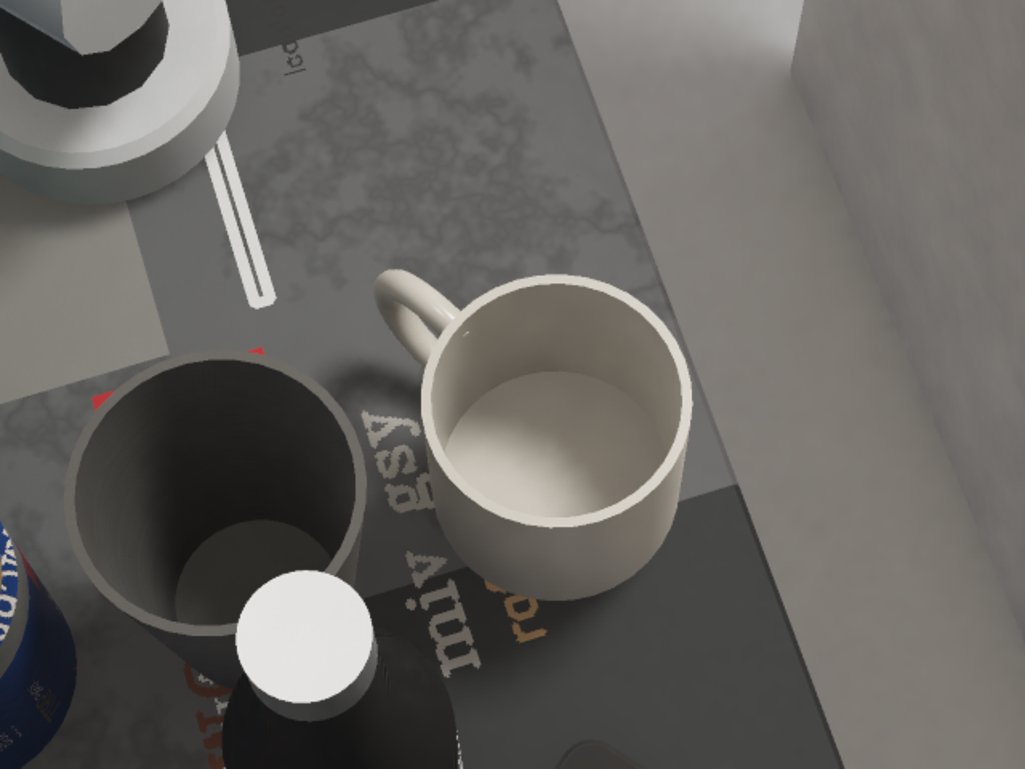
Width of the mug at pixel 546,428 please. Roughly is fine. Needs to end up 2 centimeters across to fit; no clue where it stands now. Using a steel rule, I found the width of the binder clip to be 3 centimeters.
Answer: 8 centimeters
